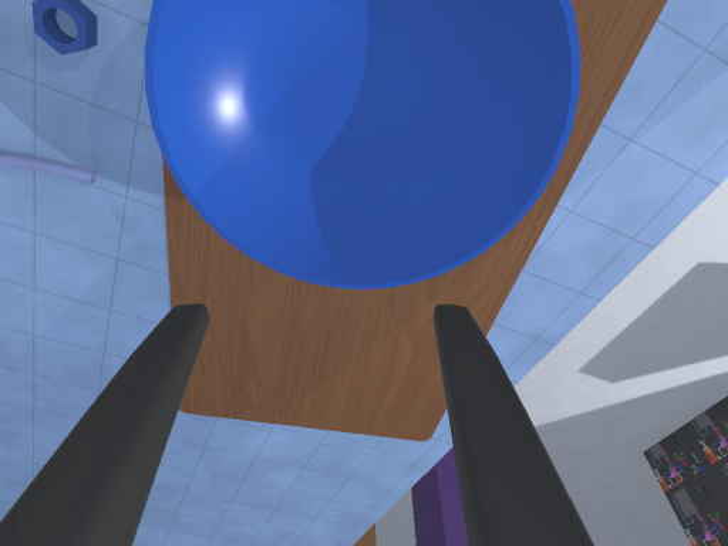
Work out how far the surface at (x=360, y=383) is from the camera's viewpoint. 331 millimetres
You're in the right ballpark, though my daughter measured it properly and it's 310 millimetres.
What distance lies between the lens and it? 310 millimetres
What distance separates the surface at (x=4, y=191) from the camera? 221 millimetres
